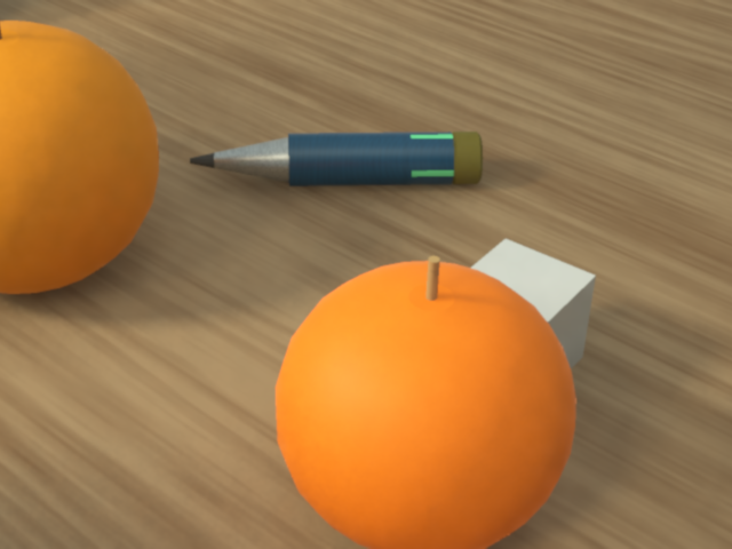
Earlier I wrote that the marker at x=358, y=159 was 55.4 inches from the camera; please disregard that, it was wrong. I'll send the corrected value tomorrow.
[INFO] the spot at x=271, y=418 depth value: 12.8 inches.
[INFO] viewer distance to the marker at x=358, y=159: 16.1 inches.
